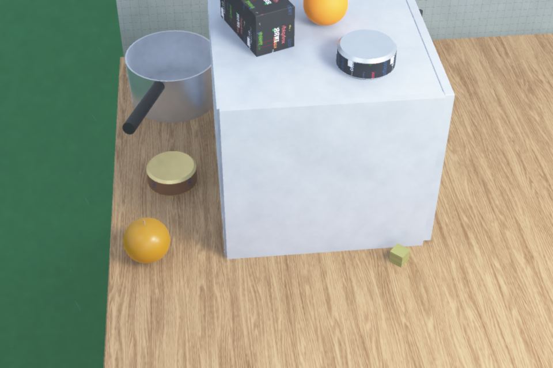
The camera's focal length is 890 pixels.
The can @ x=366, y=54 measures 8 cm across.
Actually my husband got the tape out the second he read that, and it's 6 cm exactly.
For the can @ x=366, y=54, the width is 6 cm.
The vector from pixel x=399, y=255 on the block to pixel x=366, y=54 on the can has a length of 24 cm.
